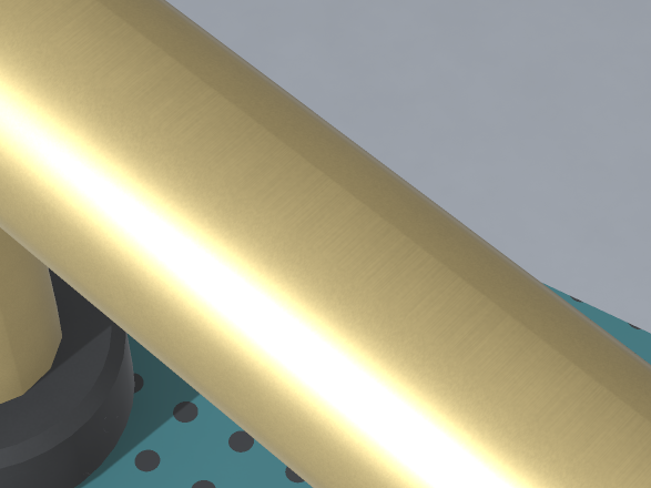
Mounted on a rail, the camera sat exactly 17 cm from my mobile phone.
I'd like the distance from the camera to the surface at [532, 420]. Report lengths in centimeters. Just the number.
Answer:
32.9
